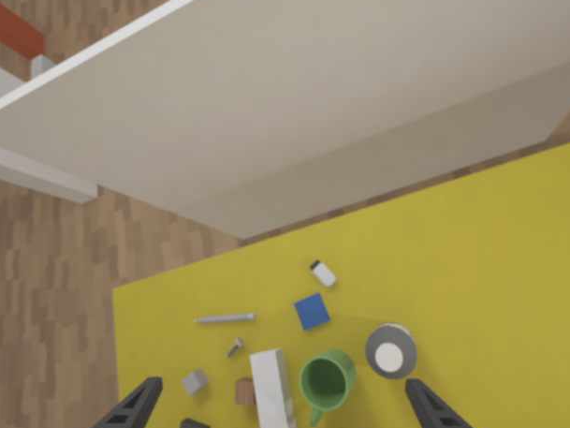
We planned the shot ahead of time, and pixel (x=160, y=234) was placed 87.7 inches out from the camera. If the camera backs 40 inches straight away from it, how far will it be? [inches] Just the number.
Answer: 127.7
